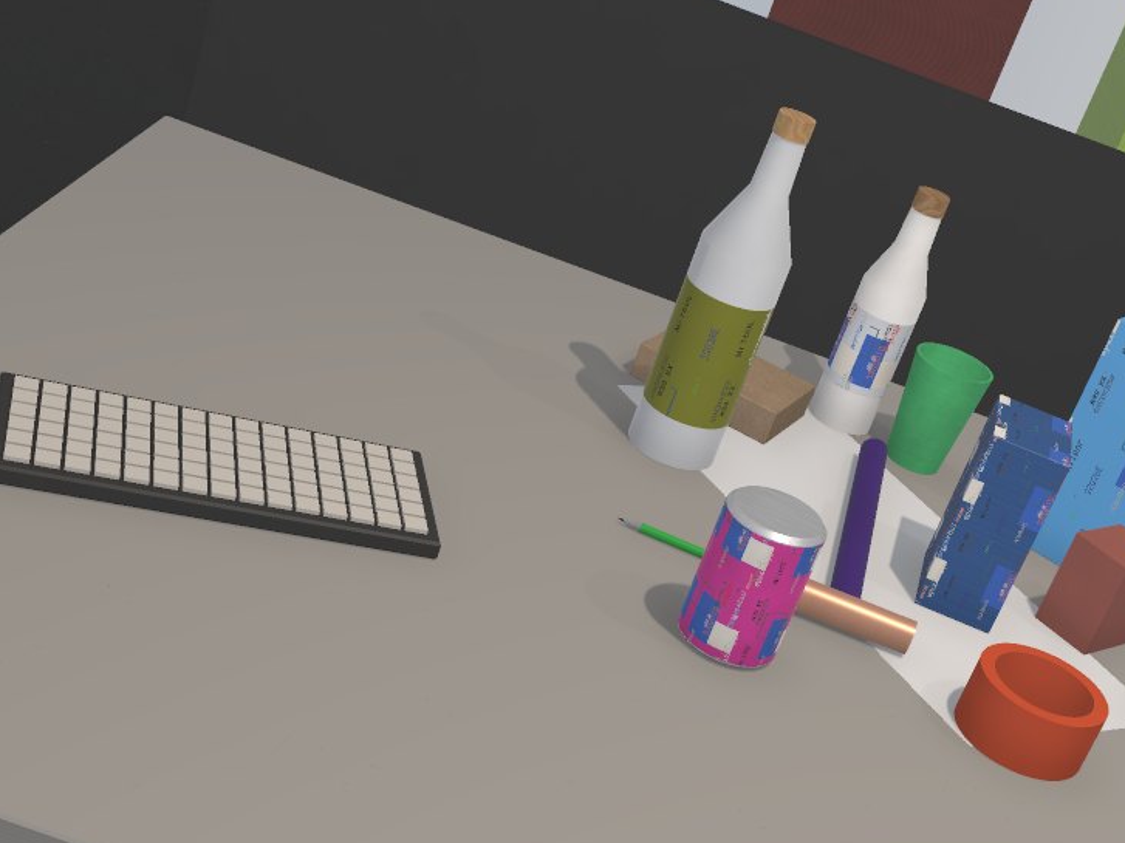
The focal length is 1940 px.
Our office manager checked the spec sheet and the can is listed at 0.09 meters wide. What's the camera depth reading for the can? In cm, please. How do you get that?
Real span = 9.0 cm (your figure)
Opposite edges: (703, 558), (799, 597)
Apparent span = √((799 - 703)² + (597 - 558)²) = 104 px
Distance from the camera = focal length · real span / apparent span = 1940 · 9.0 / 104 = 167.9 cm
